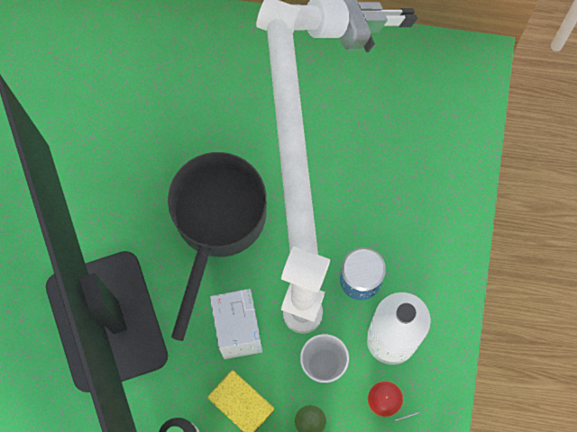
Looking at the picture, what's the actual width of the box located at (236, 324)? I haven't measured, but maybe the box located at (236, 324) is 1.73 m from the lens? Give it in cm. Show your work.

Depth: about 211.4 cm
Opposite edges: (215, 328), (256, 320)
Apparent size = sqrt((256 - 215)^2 + (328 - 320)^2) = 42 px
Focal length: about 1300 px
Real size = depth * apparent size / focal length = 211.4 * 42 / 1300 = 6.8 cm
